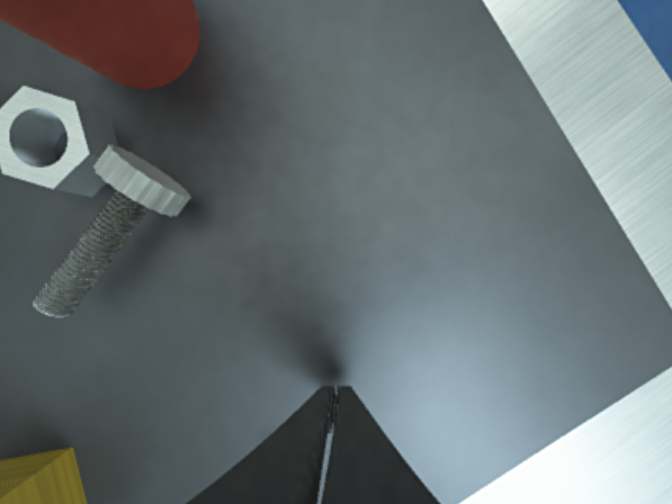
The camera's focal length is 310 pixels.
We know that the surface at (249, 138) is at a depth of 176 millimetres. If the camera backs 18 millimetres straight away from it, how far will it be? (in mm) 194
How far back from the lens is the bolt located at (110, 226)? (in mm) 155
